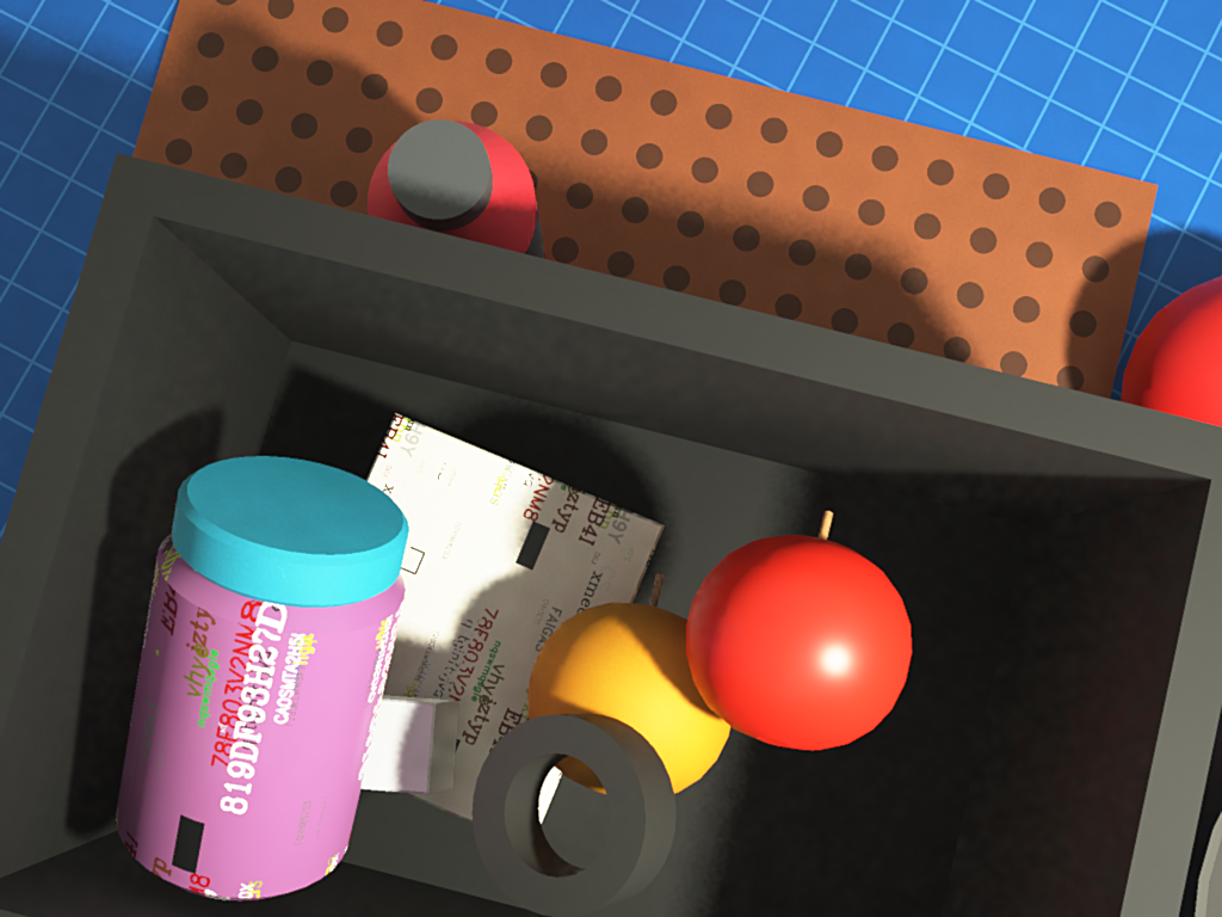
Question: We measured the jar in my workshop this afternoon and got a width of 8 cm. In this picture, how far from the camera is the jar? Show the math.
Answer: Real span ≈ 8.0 cm (from the question)
Opposite edges: (141, 660), (381, 698)
Span in pixels = √((381 − 141)² + (698 − 660)²) = 243 px
Focal length ≈ 1520 px
Depth = focal length × real span / span in pixels = 1520 × 8.0 / 243 = 50.0 cm
